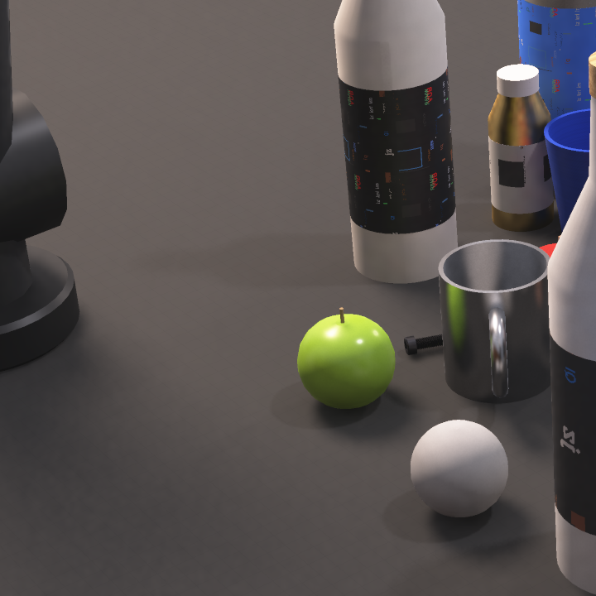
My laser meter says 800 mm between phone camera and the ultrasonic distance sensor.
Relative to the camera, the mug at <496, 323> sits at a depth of 1201 mm.
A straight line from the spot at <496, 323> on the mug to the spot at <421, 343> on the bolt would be 117 mm long.
